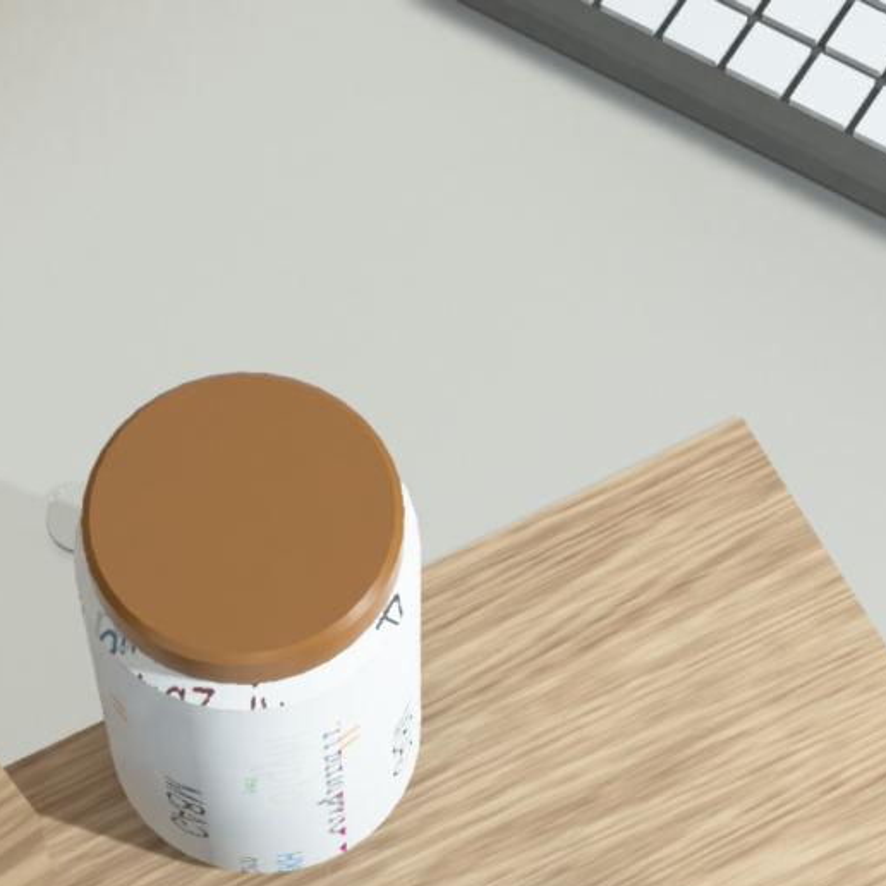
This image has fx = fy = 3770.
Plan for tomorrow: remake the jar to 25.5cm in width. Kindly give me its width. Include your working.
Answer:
Distance from the camera ≈ 83.9 cm
Edge pixels: (86, 626), (419, 618)
Apparent size = sqrt((419 - 86)^2 + (626 - 618)^2) = 333 px
Physical size = distance from the camera * apparent size / focal length = 83.9 * 333 / 3770 = 7.4 cm
